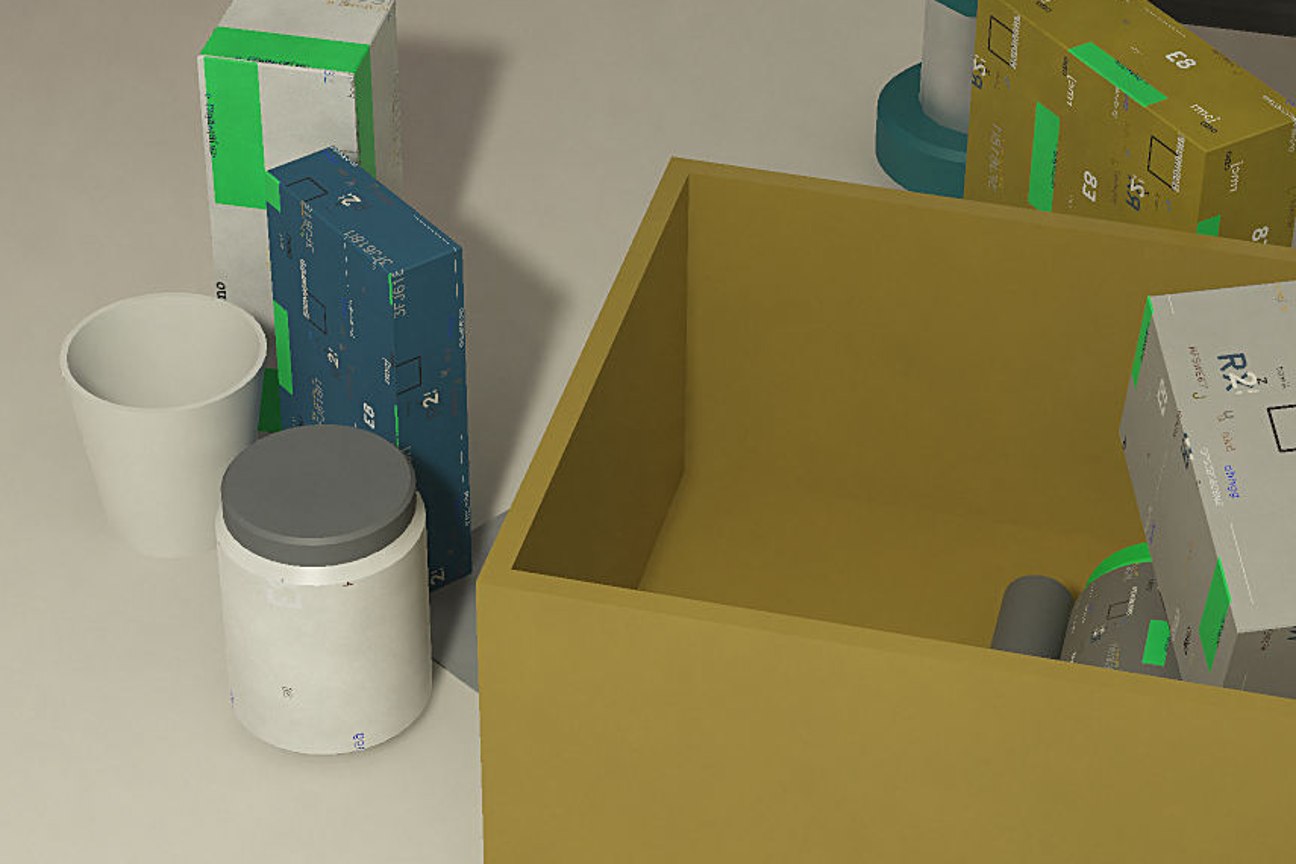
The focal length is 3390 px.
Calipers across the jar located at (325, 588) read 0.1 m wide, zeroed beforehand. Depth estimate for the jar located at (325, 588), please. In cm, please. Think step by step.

Actual size ≈ 10.0 cm (given)
Edges: (222, 595), (428, 584)
Size in pixels = √((428 − 222)² + (595 − 584)²) = 206 px
Distance = focal length × actual size / size in pixels = 3390 × 10.0 / 206 = 164.6 cm
